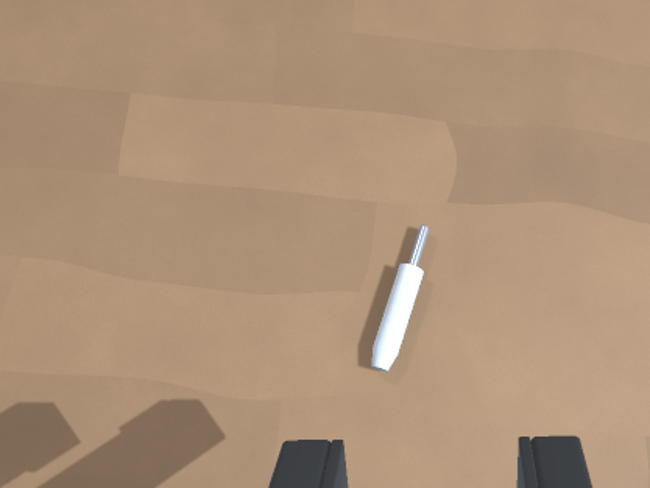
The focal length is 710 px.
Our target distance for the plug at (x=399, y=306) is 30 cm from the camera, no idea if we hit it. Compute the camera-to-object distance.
Measured from the camera, the plug at (x=399, y=306) is 26 cm away.

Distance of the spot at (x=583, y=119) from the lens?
Seen from the camera, the spot at (x=583, y=119) lies at a depth of 29 cm.

